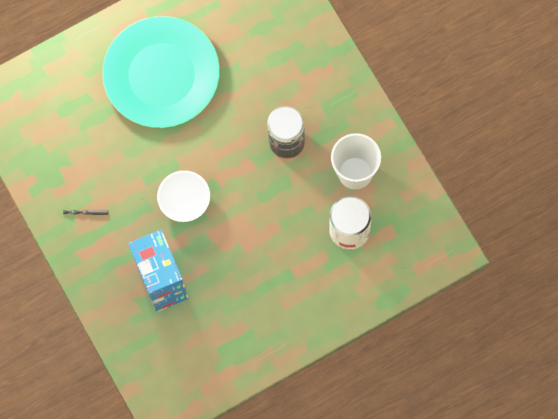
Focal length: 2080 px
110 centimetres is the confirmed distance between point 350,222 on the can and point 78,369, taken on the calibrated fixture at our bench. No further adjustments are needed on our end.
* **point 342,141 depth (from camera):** 349 centimetres
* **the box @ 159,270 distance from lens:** 337 centimetres
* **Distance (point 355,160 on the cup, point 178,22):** 39 centimetres
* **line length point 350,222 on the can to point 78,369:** 110 centimetres
